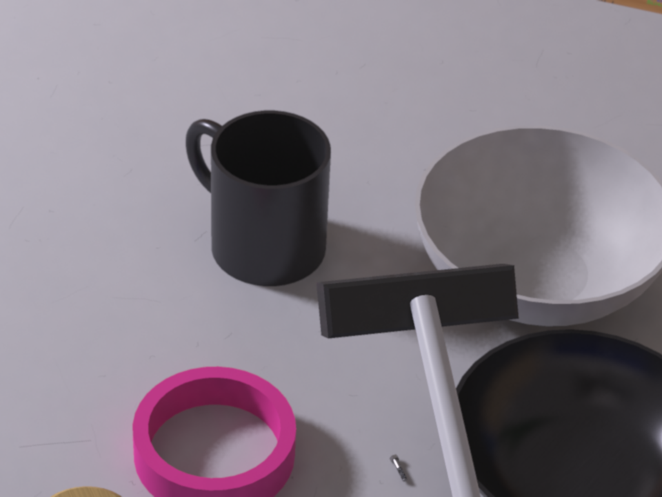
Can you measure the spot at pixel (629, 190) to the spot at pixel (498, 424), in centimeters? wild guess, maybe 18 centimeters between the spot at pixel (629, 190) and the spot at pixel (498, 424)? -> 20.6 centimeters.
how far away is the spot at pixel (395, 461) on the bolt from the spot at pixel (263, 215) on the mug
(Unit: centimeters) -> 17.5 centimeters.
